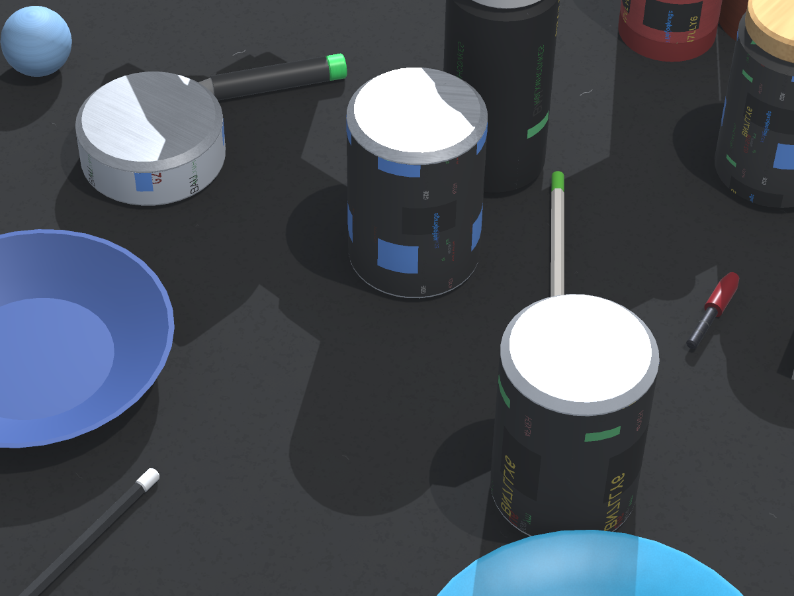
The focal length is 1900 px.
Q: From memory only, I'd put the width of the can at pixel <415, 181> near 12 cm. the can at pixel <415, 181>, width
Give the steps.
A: Distance from the camera ≈ 101.0 cm
Opposite edges: (347, 182), (484, 182)
Apparent size = 484 − 347 = 137 px
Physical size = distance from the camera × apparent size / focal length = 101.0 × 137 / 1900 = 7.3 cm
